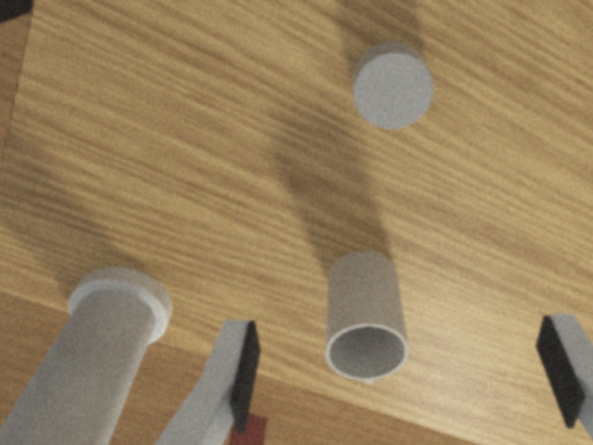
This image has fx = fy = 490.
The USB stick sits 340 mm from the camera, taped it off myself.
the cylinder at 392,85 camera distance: 331 mm
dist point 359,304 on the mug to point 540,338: 263 mm
